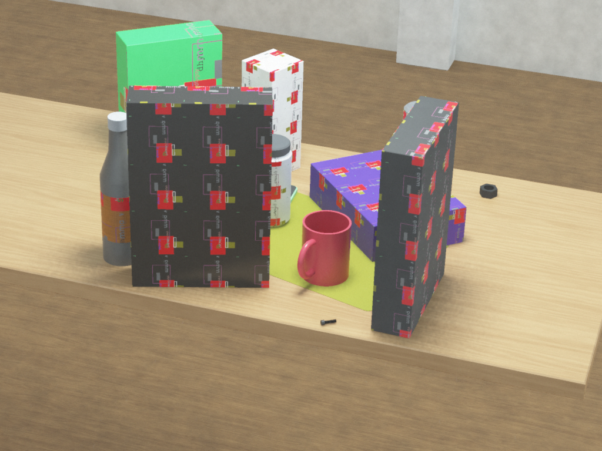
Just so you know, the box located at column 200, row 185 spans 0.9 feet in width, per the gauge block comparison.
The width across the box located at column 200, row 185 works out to 0.9 feet.
